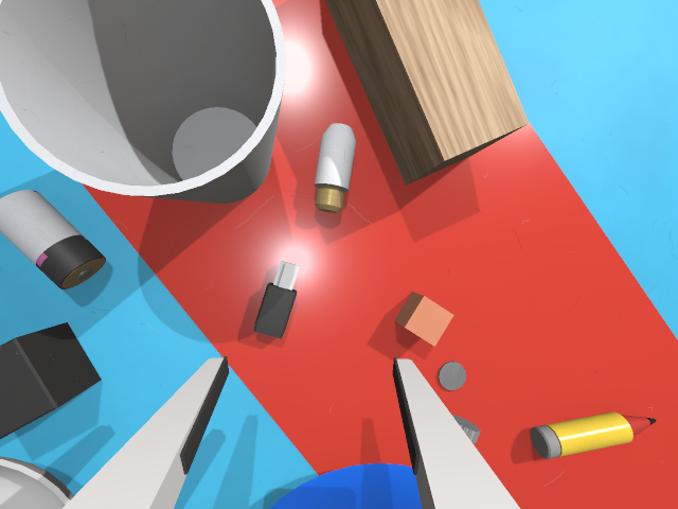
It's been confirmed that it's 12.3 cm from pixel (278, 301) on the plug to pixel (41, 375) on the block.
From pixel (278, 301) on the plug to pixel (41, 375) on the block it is 12.3 cm.
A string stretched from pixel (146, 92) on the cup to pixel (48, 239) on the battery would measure 9.5 cm.
